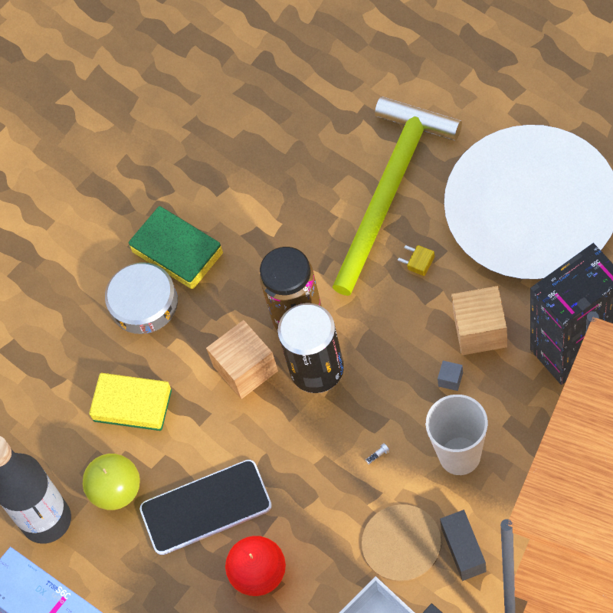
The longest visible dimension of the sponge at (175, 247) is 0.3 feet.
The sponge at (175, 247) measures 0.2 feet across.
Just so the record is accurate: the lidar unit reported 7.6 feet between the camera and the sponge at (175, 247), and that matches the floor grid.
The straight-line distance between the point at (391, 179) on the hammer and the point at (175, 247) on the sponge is 0.9 feet.
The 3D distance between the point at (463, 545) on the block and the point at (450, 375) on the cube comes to 0.7 feet.
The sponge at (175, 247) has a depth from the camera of 7.6 feet.
